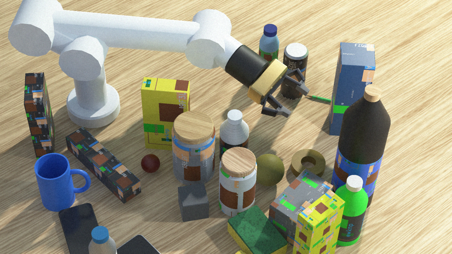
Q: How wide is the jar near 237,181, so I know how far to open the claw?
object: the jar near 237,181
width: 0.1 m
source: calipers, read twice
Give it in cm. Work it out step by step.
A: Actual span ≈ 10.0 cm, as given
No estimate is needed, so the answer is 10.0 cm.
